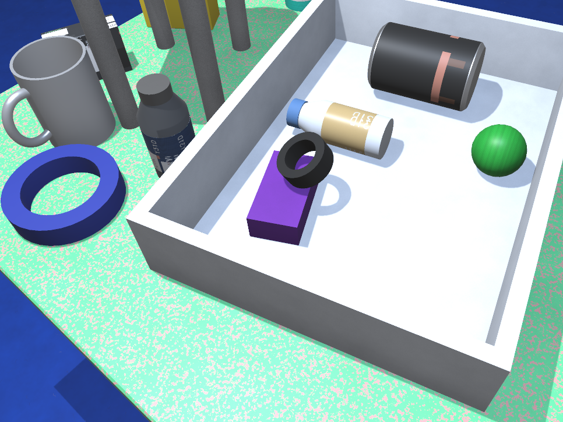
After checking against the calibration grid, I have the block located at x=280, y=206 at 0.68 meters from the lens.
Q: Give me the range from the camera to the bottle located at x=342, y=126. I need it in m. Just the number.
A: 0.743
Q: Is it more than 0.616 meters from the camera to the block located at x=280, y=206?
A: yes
